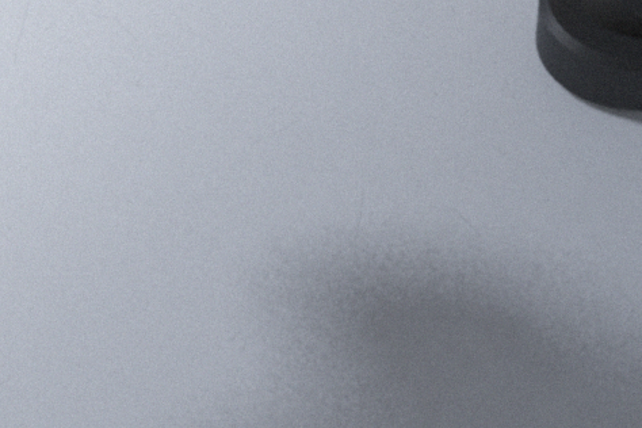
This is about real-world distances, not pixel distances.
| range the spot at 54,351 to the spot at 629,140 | 0.31 m |
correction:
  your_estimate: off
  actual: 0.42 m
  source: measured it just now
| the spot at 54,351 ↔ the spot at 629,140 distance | 0.42 m |
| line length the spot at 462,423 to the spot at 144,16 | 0.42 m |
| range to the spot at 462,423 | 2.32 m |
